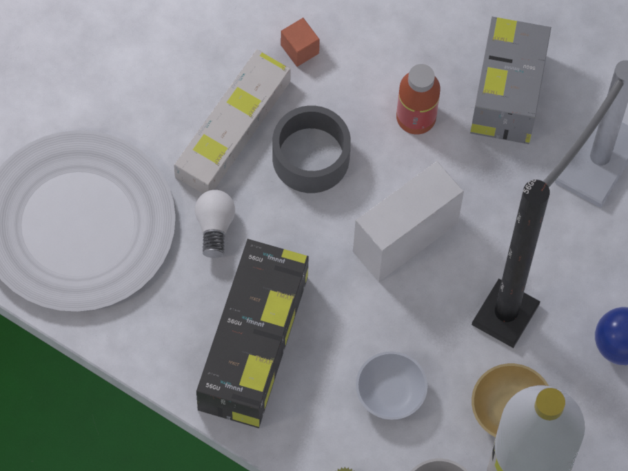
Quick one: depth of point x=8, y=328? 3.86 m
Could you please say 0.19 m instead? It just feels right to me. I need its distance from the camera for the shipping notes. 3.86 m
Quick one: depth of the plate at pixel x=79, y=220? 3.01 m
